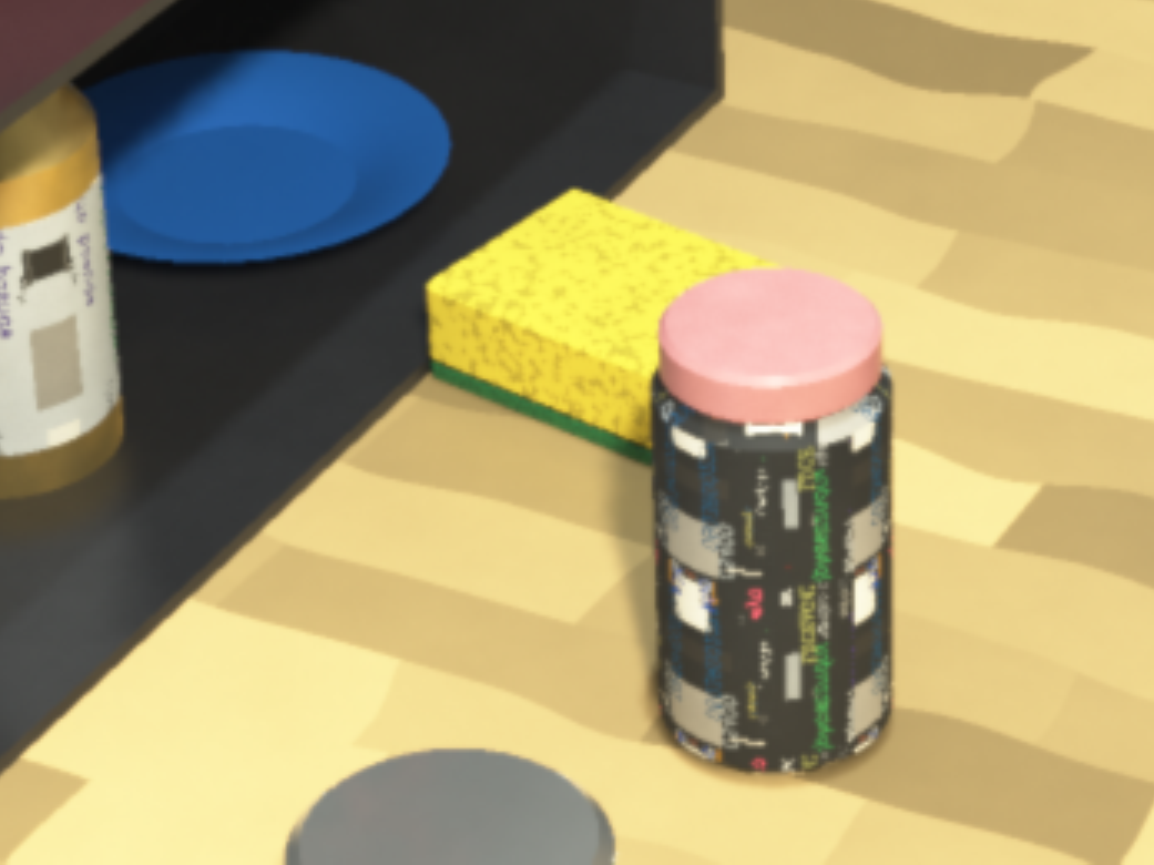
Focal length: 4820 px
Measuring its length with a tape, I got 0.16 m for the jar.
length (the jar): 0.16 m
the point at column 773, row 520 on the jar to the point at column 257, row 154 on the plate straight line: 0.45 m
